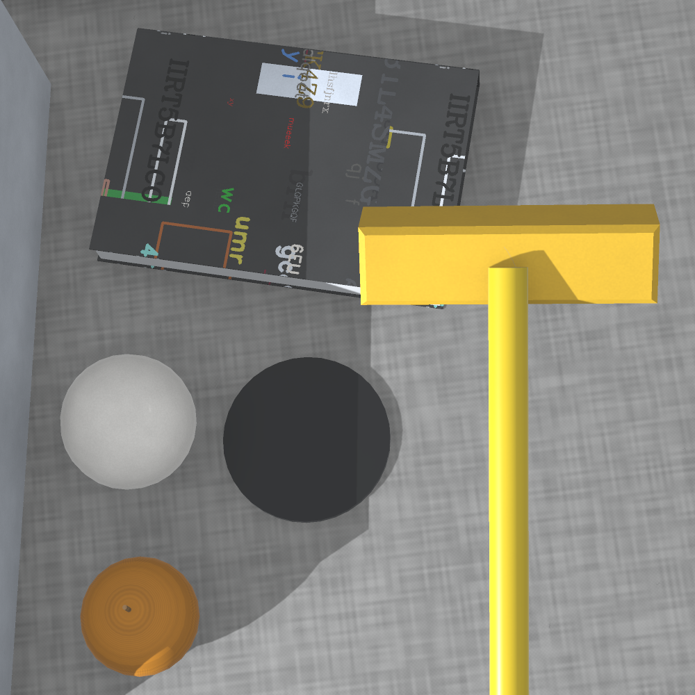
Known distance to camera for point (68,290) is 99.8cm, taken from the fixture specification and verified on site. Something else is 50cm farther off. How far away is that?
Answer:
It works out to 149.8cm.
